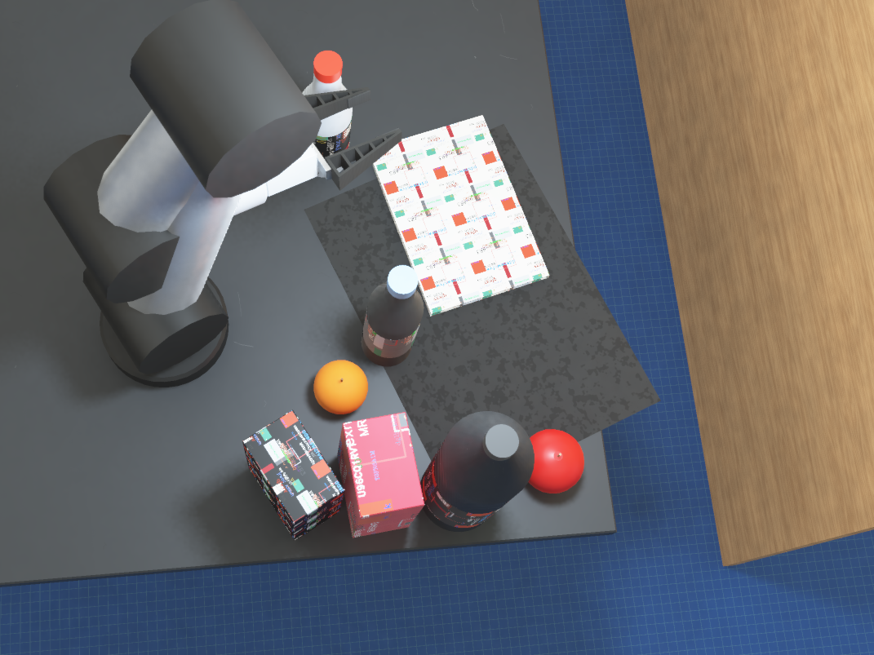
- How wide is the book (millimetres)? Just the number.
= 153
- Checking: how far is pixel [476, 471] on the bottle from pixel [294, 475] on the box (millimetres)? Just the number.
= 199
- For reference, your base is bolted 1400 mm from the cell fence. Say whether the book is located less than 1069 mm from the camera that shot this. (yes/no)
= No
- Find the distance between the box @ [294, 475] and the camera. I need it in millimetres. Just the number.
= 1177
